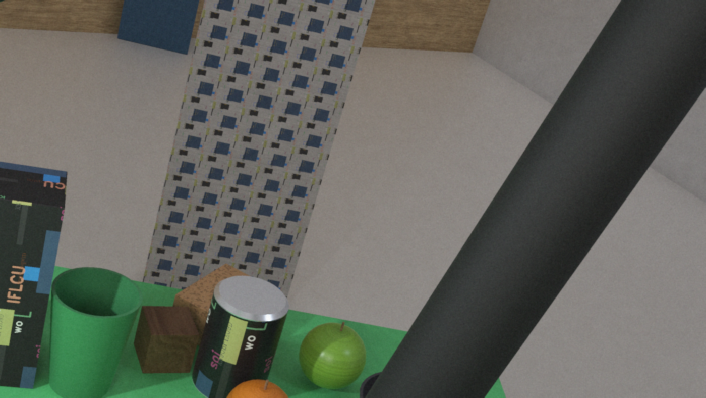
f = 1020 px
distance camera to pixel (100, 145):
323 centimeters
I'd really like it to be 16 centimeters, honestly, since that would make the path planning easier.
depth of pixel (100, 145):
323 centimeters
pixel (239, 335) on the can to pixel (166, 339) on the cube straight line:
8 centimeters
